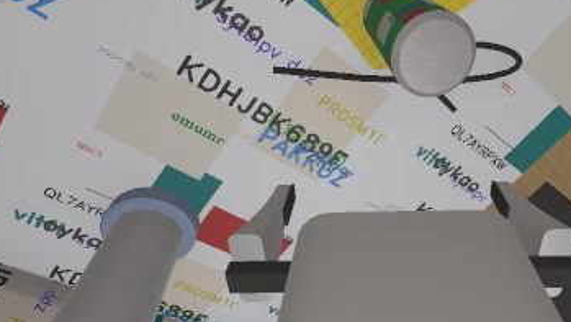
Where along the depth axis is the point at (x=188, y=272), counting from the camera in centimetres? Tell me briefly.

The point at (x=188, y=272) sits about 50.1 cm away.

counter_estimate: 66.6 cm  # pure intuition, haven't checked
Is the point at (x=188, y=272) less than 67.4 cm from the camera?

yep

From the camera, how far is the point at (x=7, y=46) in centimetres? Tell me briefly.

Looks like 37.2 cm.

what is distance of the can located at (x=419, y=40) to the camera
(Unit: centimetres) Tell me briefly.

About 21.3 cm from the camera.

